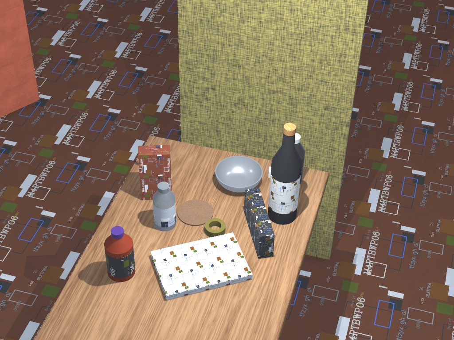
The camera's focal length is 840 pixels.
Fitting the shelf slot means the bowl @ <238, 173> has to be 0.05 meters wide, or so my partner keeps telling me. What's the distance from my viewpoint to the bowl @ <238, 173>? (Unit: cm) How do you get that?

Real size: about 12.8 cm
Opposite edges: (215, 174), (262, 174)
Size in the image = 262 - 215 = 47 px
Distance = focal length * real size / size in the image = 840 * 12.8 / 47 = 228.8 cm
